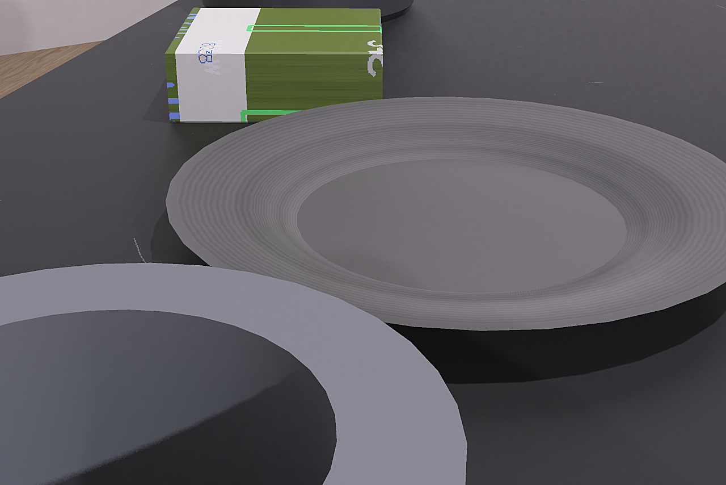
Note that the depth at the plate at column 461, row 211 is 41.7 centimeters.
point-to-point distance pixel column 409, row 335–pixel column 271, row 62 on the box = 21.2 centimeters
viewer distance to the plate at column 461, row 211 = 41.7 centimeters
